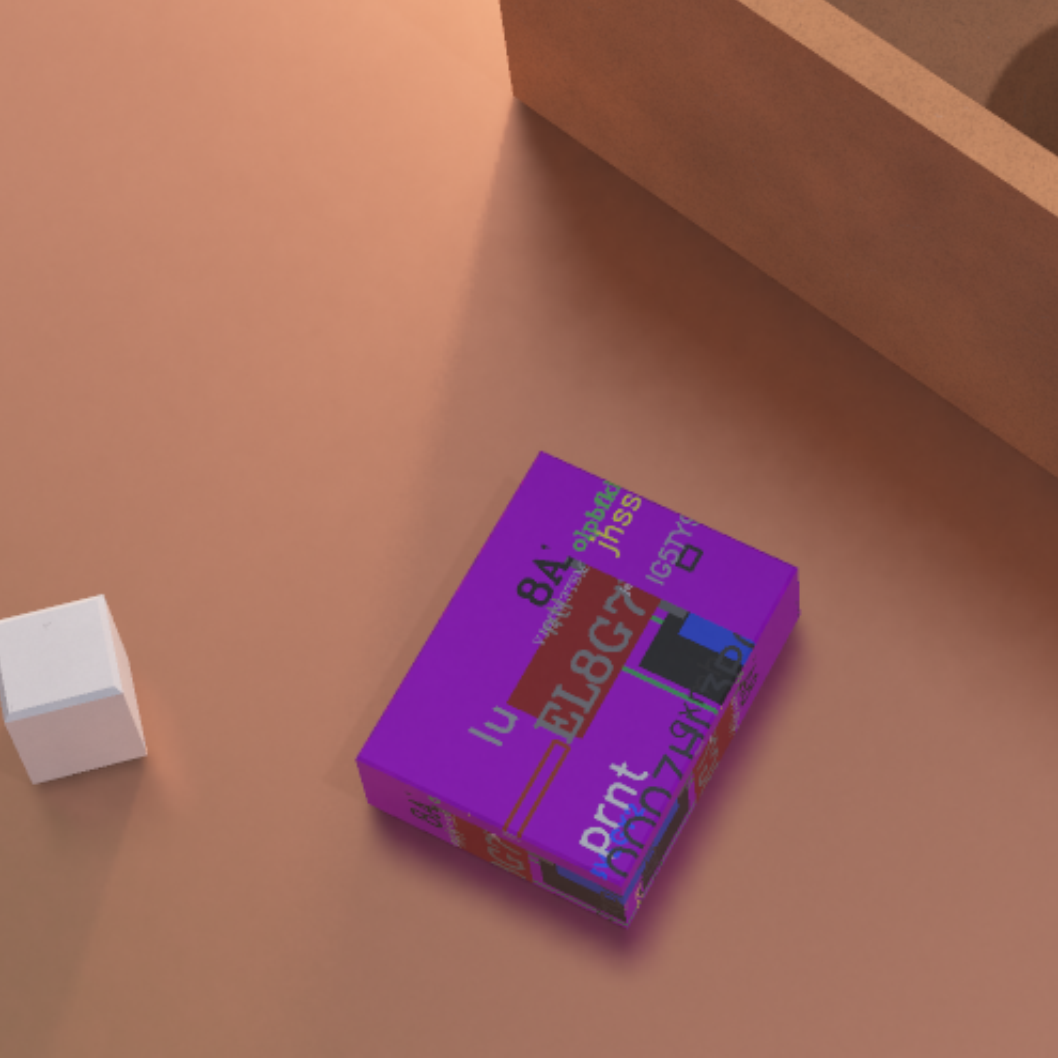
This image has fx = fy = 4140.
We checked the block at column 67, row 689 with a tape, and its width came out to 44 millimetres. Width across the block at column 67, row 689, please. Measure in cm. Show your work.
Physical span ~ 4.4 cm (given)
Answer: 4.4 cm
